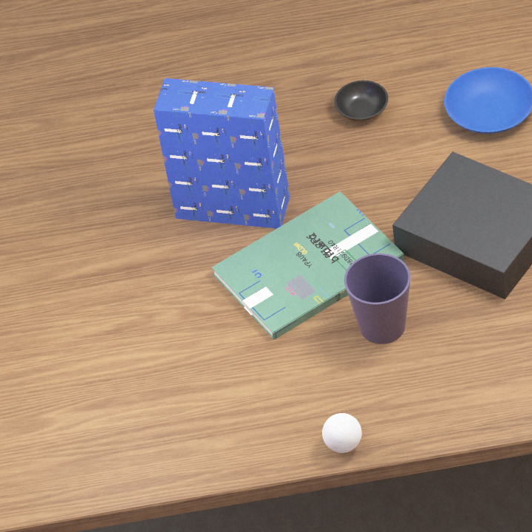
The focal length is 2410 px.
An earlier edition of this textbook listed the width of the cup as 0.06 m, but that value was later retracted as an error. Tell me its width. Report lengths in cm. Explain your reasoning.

Depth ≈ 311.0 cm
Edge pixels: (349, 298), (408, 298)
Size in pixels = 408 - 349 = 59 px
True size = depth * size in pixels / focal length = 311.0 * 59 / 2410 = 7.6 cm
